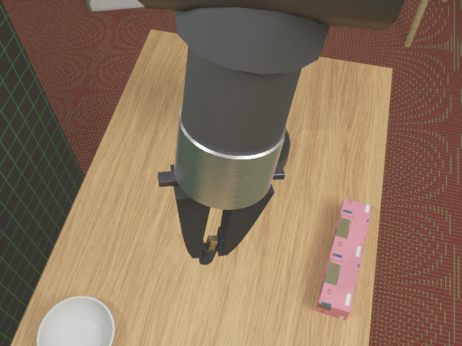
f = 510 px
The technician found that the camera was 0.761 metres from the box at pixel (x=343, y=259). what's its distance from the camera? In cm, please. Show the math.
Depth = 76.1 cm (your figure)
No estimate is needed, so the answer is 76.1 cm.
